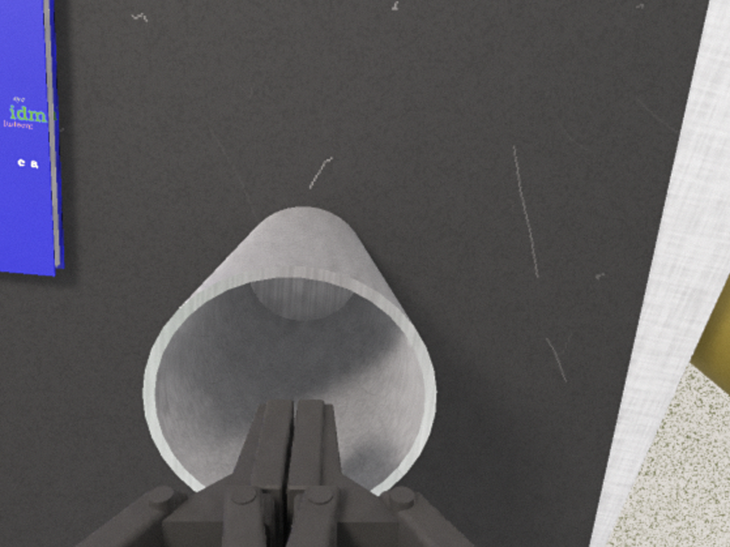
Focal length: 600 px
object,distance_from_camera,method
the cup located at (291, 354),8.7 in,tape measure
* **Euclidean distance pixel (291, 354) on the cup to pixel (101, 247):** 3.4 in
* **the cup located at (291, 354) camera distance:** 8.7 in
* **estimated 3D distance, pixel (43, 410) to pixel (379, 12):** 8.3 in
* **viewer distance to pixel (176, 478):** 10.6 in
